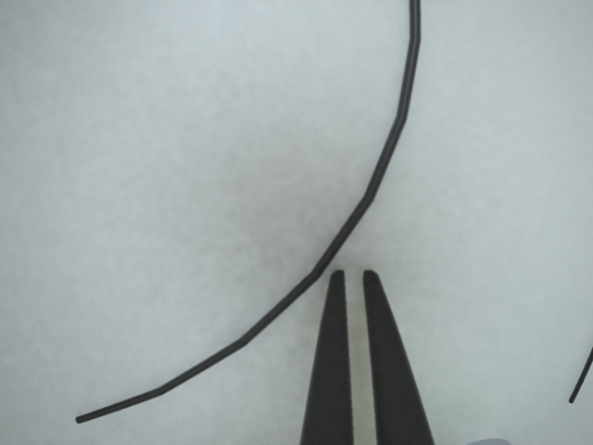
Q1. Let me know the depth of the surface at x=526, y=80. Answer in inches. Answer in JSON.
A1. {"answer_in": 3.7}

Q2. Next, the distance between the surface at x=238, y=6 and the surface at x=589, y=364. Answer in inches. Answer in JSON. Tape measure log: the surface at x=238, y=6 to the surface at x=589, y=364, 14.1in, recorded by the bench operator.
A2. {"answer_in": 14.1}

